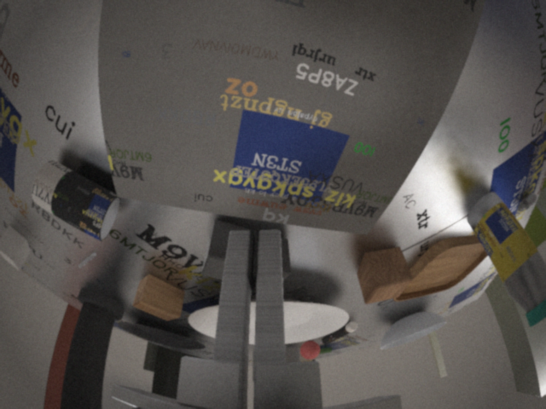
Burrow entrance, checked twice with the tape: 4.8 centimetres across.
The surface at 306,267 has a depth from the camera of 18.5 centimetres.
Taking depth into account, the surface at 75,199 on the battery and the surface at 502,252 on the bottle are 30.8 centimetres apart.
